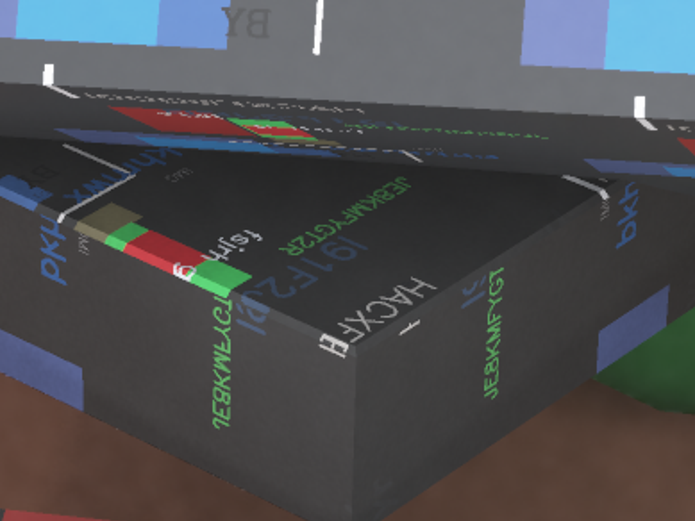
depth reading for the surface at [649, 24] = 42.3 centimeters
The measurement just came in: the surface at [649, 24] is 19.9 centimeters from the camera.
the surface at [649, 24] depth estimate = 19.9 centimeters
